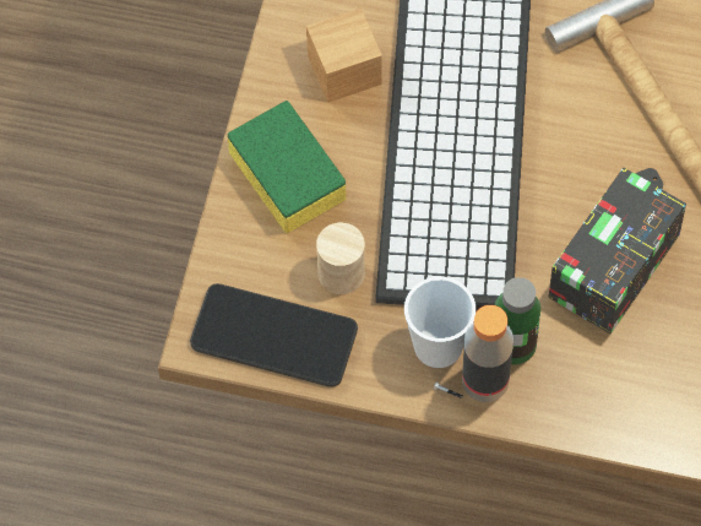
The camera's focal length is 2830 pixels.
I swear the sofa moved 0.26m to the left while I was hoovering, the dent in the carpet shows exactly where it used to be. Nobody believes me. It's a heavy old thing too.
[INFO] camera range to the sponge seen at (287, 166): 2.7m
